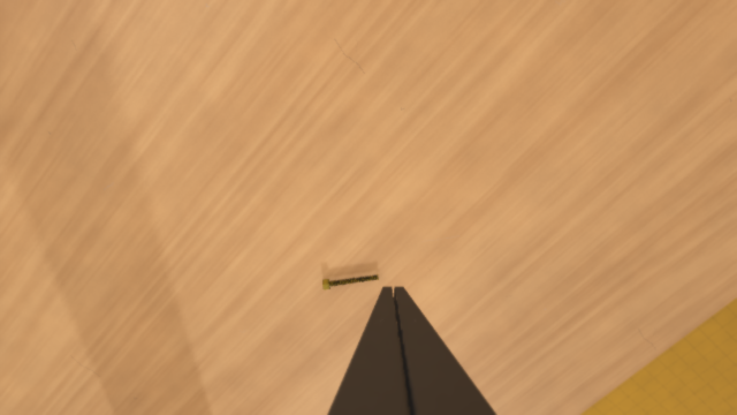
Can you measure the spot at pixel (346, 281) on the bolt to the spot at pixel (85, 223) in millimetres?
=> 153mm
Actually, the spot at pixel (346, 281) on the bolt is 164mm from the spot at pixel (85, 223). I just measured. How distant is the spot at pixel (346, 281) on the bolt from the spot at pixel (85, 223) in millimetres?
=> 164mm
